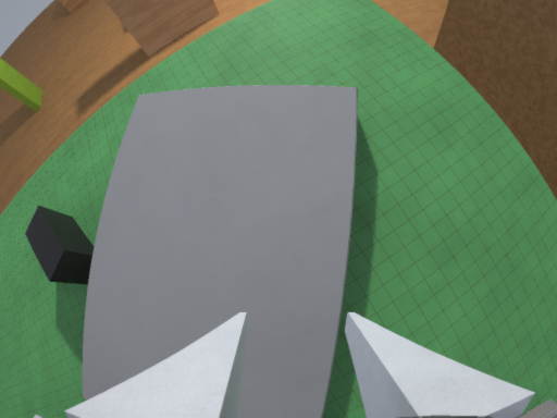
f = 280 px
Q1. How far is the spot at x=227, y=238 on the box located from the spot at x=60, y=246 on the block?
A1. 125 mm.

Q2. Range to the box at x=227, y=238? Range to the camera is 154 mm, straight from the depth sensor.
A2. 154 mm.

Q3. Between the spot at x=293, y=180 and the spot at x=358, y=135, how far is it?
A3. 65 mm.

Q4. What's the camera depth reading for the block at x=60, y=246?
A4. 160 mm.

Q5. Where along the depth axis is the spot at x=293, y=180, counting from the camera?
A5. 156 mm.

